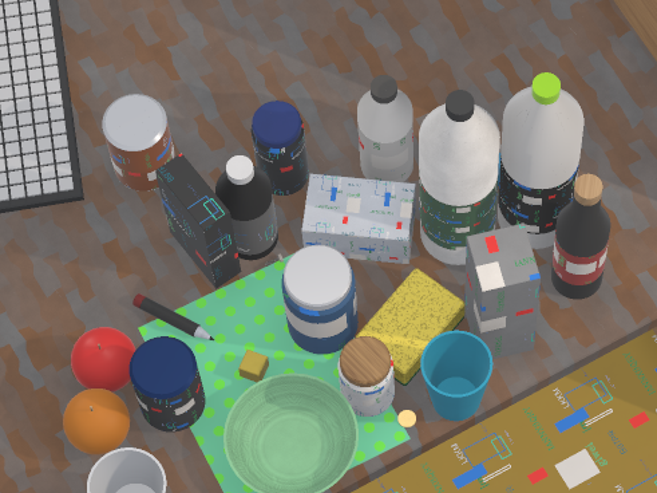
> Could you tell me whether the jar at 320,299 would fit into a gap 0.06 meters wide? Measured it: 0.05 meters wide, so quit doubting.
Yes.
